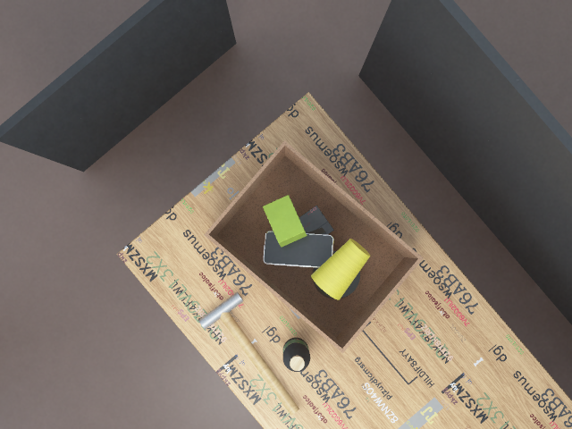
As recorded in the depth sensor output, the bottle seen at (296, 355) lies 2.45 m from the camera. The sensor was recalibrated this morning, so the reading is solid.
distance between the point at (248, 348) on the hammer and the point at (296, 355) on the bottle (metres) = 0.28
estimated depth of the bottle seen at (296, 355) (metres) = 2.45
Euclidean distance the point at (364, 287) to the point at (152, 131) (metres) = 1.27
